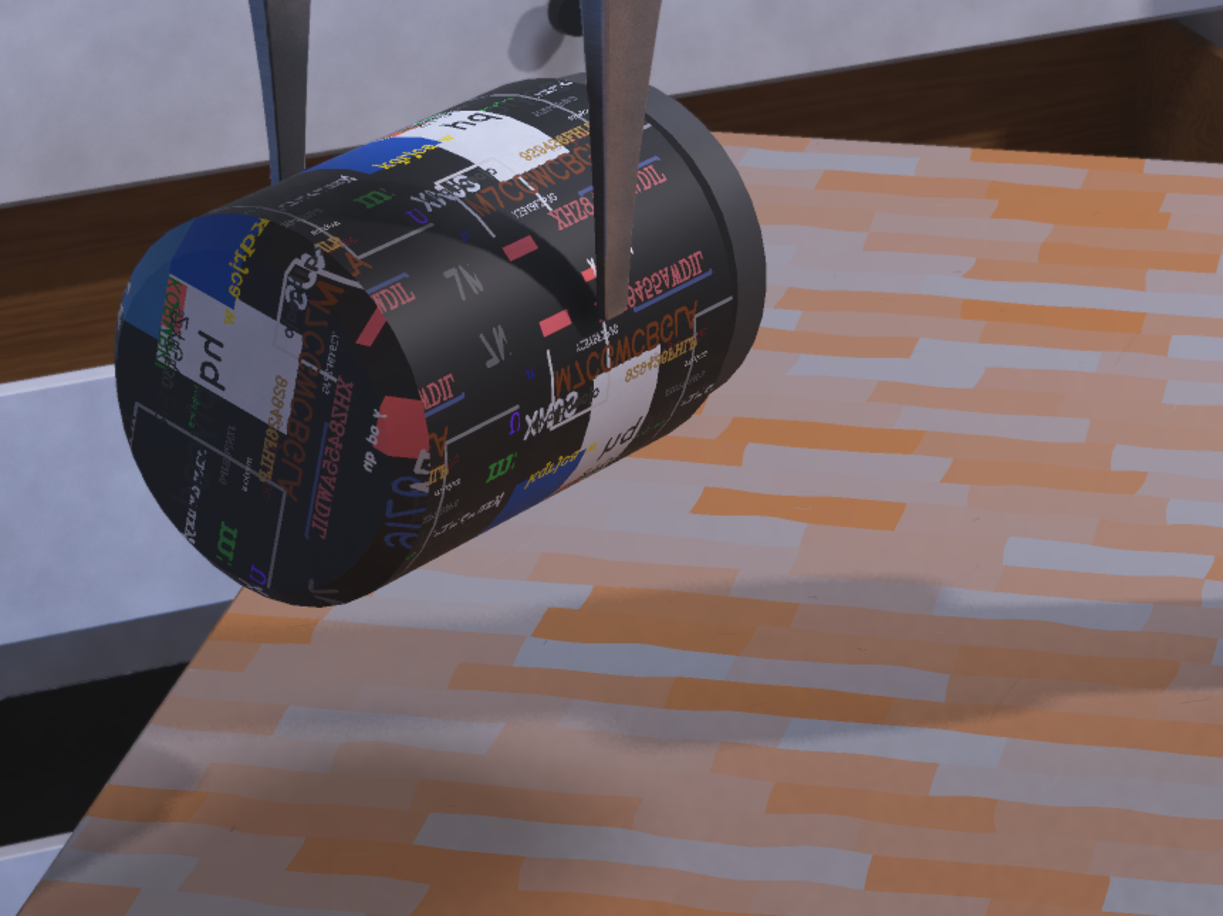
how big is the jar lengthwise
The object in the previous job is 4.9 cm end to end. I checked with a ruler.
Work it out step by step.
Distance ≈ 111.7 cm
Endpoints: (143, 475), (740, 177)
Size in the image = √((740 - 143)² + (475 - 177)²) = 667 px
Focal length ≈ 5100 px
Physical size = distance · size in the image / focal length = 111.7 · 667 / 5100 = 14.6 cm
